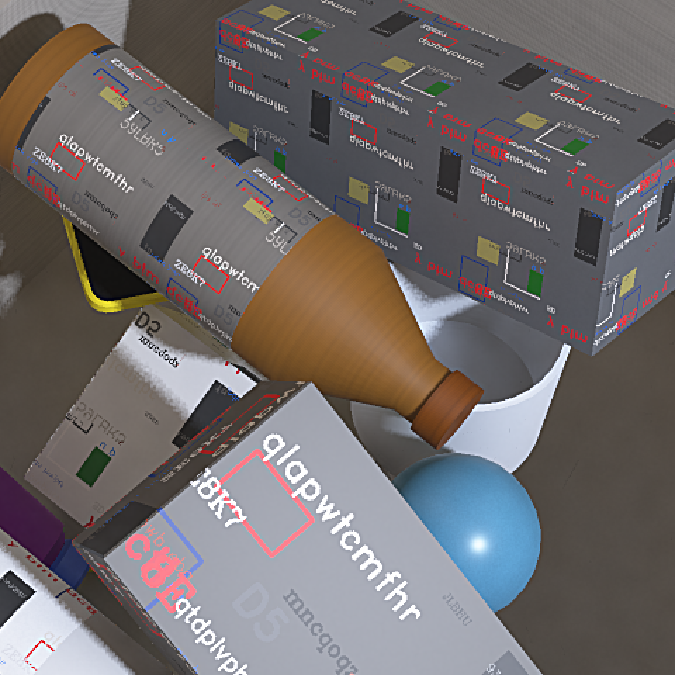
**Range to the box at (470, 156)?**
The depth of the box at (470, 156) is 839 millimeters.

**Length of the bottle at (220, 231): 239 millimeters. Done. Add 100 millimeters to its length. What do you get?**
Going by the figure you gave, it's 339 millimeters.

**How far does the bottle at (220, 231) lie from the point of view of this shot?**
The bottle at (220, 231) has a depth from the camera of 901 millimeters.

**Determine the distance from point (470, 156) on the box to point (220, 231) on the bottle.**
In the real scene, point (470, 156) on the box and point (220, 231) on the bottle are separated by 108 millimeters, point to point.

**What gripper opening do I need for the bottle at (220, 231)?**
For the bottle at (220, 231), the width is 71 millimeters.

